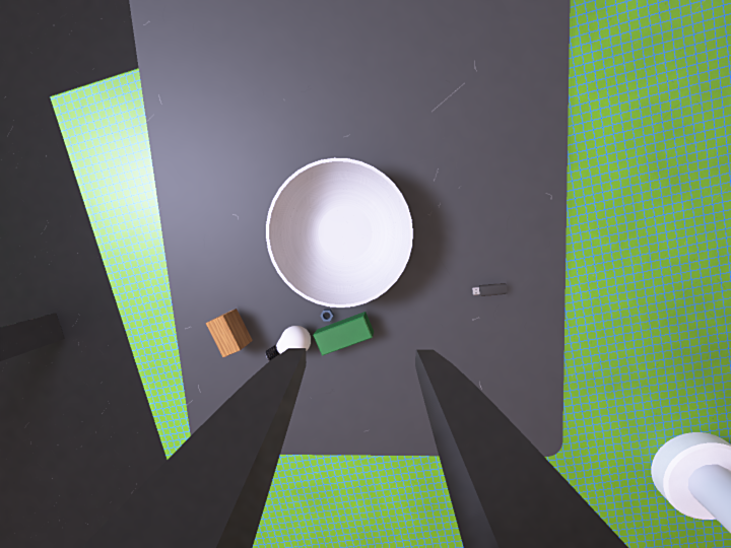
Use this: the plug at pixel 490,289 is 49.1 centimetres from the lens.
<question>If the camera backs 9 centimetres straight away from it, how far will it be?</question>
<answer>Going by the figure you gave, it's 58.1 centimetres.</answer>
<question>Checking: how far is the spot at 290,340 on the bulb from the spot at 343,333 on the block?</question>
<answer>It comes to 7.3 centimetres.</answer>
